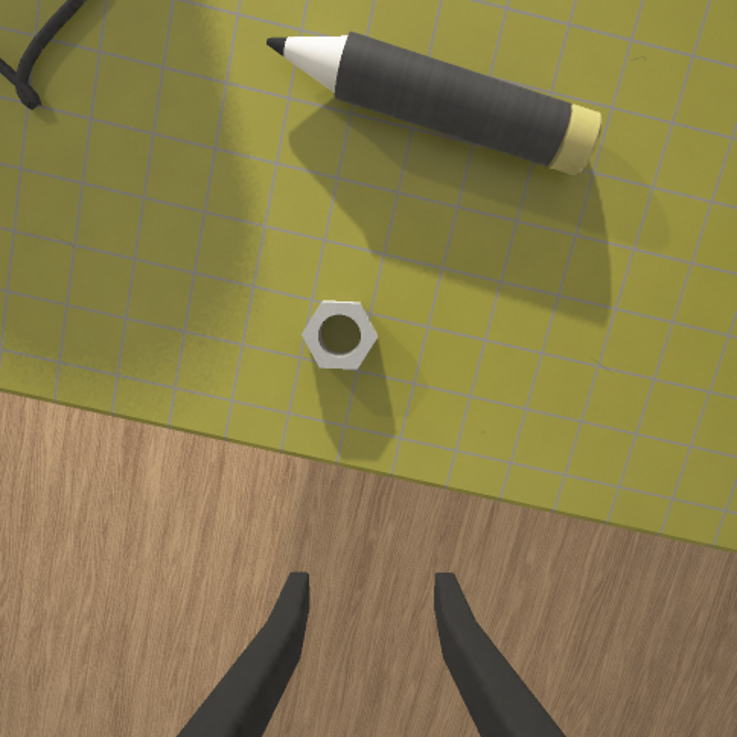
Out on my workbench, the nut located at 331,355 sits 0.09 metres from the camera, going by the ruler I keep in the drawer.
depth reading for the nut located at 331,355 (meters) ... 0.09
